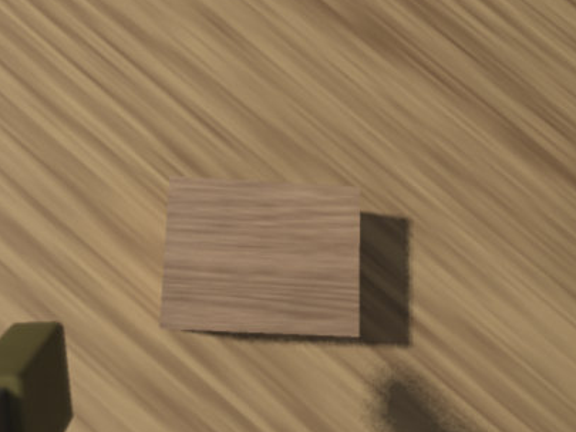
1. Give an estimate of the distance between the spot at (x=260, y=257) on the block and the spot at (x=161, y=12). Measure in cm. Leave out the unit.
12.6
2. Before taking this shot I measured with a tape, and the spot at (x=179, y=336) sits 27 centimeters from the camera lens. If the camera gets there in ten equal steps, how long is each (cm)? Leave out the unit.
2.7
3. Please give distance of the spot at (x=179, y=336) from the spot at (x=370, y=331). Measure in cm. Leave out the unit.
7.8
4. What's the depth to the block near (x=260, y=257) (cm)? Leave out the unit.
23.6
